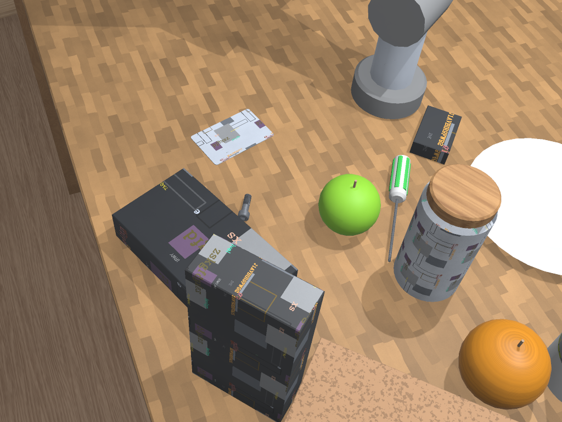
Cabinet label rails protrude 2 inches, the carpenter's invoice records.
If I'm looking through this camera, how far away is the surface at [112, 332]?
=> The camera is separated from the surface at [112, 332] by 53.5 inches.
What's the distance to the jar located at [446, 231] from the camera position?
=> The distance between the lens and the jar located at [446, 231] is 22.9 inches.
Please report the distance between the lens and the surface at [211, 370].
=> The distance between the lens and the surface at [211, 370] is 23 inches.
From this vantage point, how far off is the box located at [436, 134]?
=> Measured from the camera, the box located at [436, 134] is 31.3 inches away.
